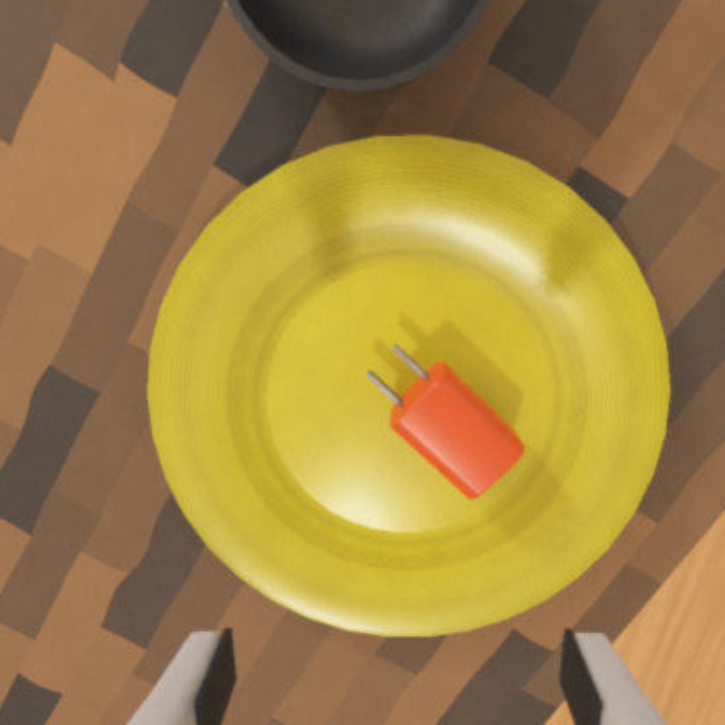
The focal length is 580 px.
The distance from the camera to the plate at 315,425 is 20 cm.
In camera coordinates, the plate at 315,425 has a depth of 20 cm.
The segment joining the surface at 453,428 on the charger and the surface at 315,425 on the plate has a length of 5 cm.
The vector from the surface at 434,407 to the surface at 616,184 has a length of 9 cm.
